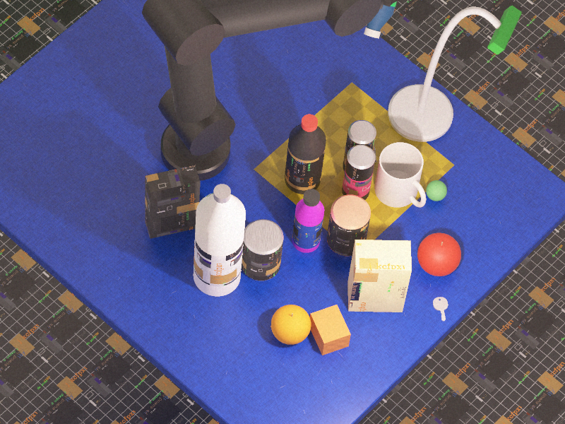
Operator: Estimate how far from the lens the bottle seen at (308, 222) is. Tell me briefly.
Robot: About 4.08 m from the camera.
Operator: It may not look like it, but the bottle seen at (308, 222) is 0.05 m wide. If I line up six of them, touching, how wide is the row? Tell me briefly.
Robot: It works out to 0.3 m.
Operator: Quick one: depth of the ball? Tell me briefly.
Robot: 4.18 m from the camera.
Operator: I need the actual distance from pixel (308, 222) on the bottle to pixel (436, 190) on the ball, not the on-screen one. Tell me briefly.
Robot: 0.28 m
